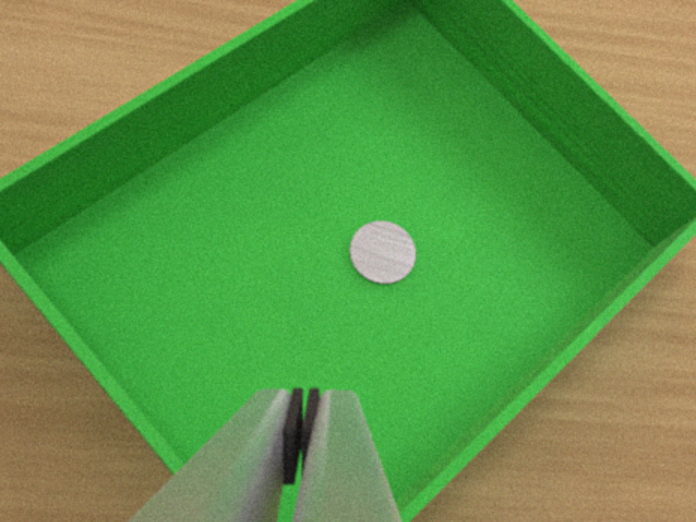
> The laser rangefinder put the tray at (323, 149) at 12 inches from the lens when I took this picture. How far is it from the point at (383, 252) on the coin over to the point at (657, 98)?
About 6 inches.
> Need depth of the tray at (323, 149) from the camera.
12 inches.
